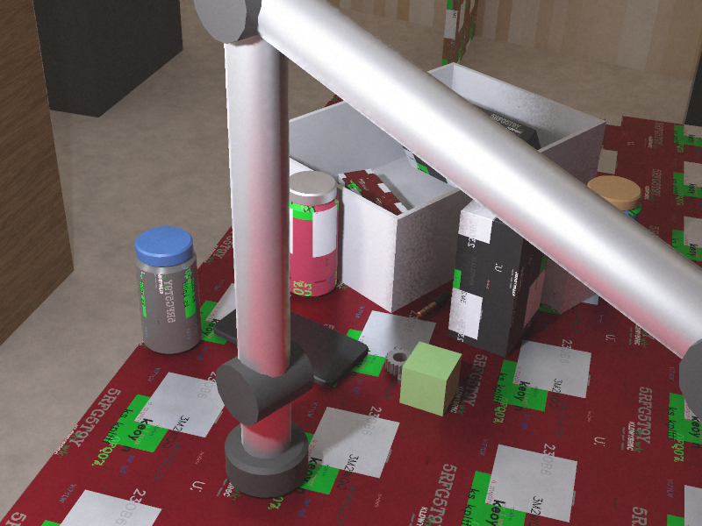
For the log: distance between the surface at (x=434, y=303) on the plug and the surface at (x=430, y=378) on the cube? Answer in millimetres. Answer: 174
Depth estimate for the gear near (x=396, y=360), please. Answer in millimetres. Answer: 991
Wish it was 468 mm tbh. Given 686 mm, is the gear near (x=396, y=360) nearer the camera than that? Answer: no
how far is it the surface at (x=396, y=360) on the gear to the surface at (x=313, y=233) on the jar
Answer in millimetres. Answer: 164
